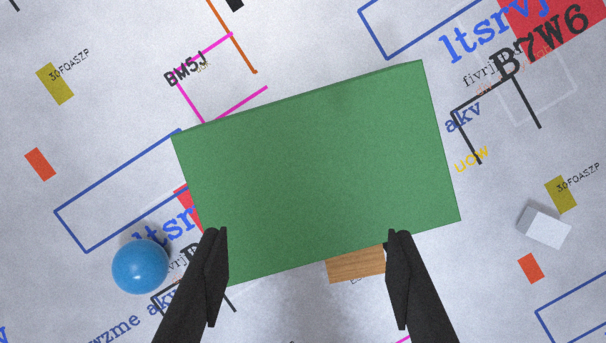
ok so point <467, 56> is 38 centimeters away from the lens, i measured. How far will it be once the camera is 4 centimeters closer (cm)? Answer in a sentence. It works out to 34 centimeters.
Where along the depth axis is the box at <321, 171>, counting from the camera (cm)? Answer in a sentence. Relative to the camera, the box at <321, 171> sits at a depth of 31.4 centimeters.
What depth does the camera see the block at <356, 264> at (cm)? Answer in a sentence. Measured from the camera, the block at <356, 264> is 38.8 centimeters away.
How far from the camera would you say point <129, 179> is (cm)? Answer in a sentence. The camera depth at point <129, 179> is 39.9 centimeters.
